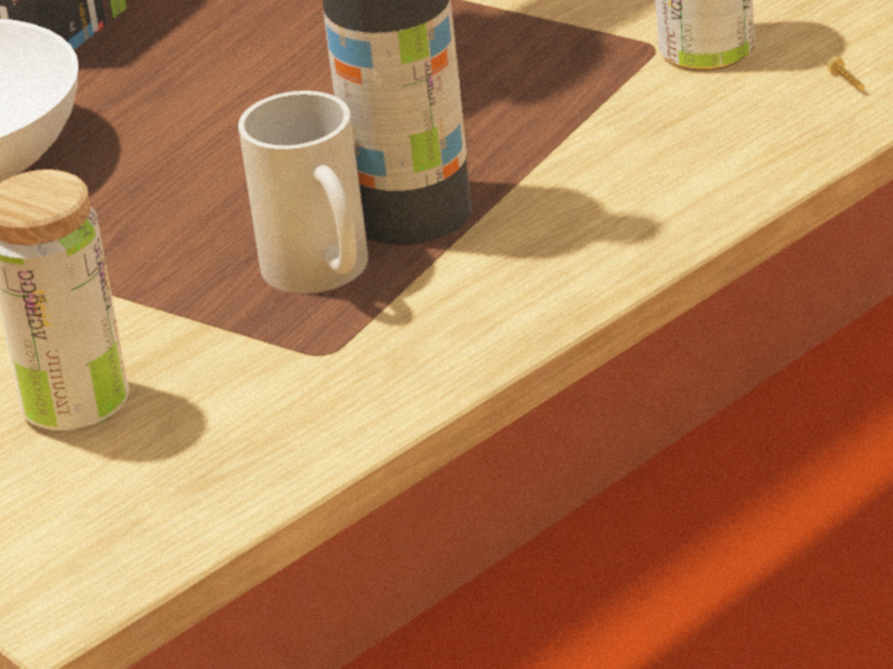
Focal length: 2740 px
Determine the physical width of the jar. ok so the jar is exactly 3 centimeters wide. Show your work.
Actual size = 3.0 cm (as stated)
There's nothing to calculate: the width is 3.0 cm.
